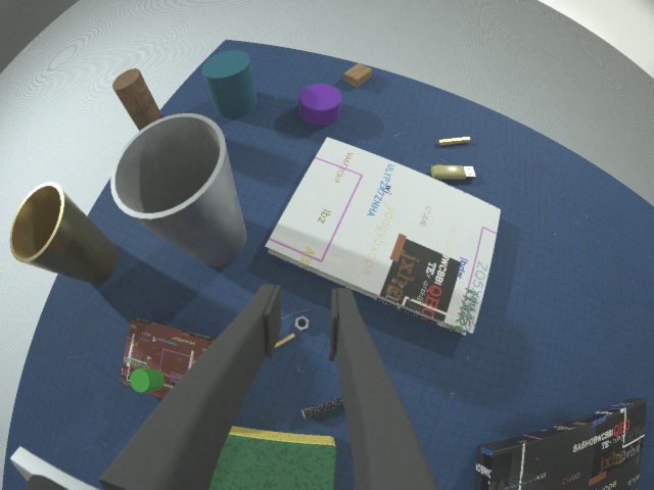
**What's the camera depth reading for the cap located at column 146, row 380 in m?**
0.169

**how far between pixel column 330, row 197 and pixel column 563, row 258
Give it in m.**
0.248

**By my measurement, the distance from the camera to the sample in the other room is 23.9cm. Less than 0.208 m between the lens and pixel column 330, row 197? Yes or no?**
No

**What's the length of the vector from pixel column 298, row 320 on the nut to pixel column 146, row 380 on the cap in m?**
0.12

